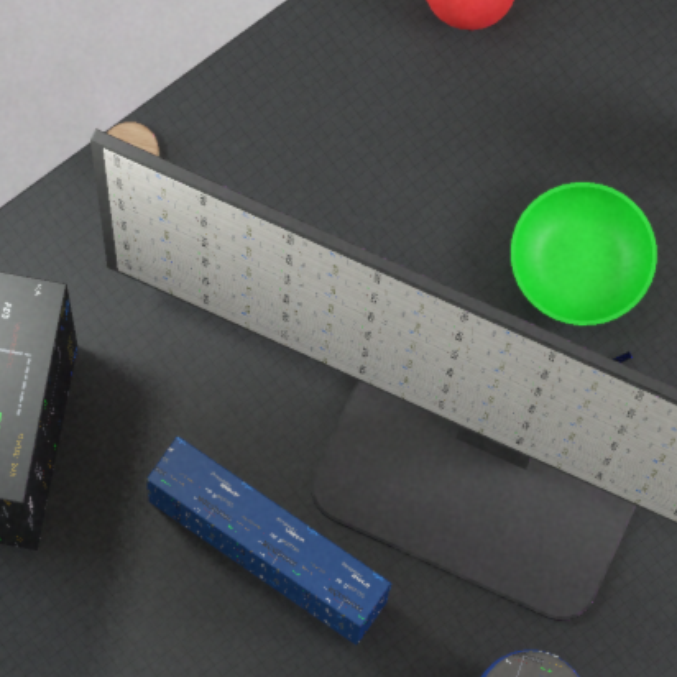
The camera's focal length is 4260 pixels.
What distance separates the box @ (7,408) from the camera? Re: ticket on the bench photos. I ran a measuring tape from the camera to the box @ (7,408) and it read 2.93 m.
The stated value is 2.93 m.
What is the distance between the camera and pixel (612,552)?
It's 3.13 m away.
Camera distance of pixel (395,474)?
It's 3.14 m away.
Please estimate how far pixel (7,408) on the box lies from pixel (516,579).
Straight line: 0.43 m.
